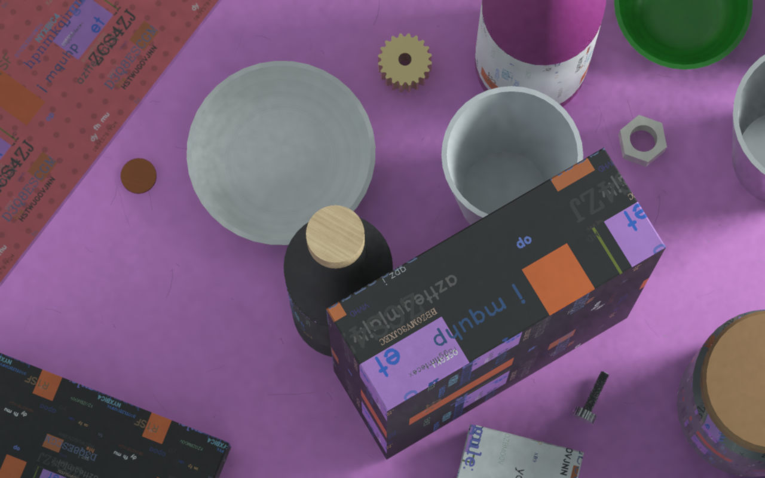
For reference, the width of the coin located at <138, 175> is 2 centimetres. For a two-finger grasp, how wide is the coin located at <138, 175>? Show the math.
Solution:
True size = 2.0 cm (given)
There's nothing to calculate: the width is 2.0 cm.
